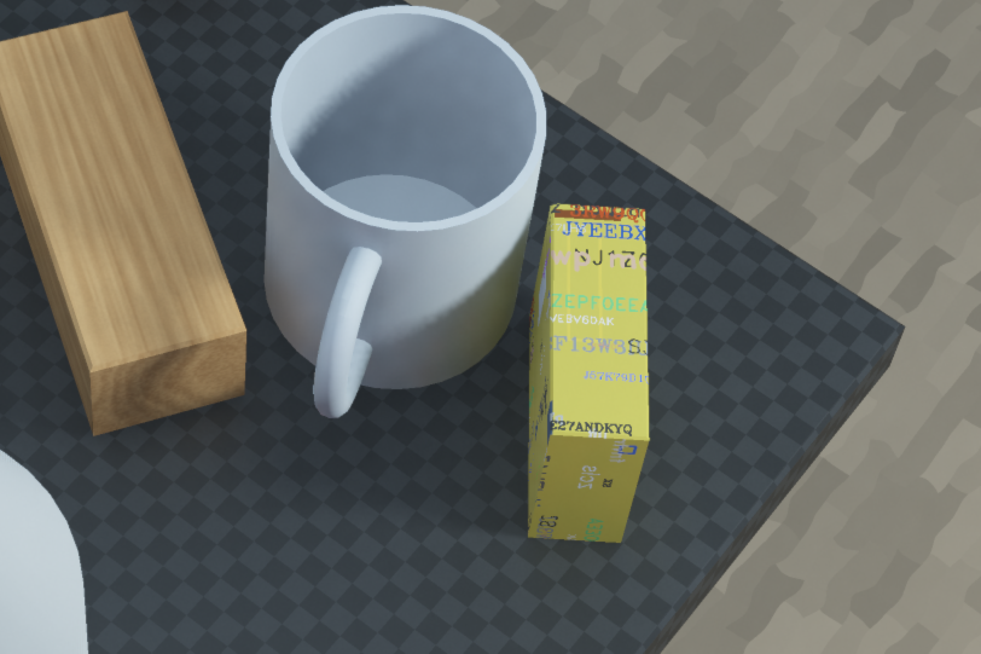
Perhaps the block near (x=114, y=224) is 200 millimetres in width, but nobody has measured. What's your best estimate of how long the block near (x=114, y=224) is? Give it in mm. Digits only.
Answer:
134
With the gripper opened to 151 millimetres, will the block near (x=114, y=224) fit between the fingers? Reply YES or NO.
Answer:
YES
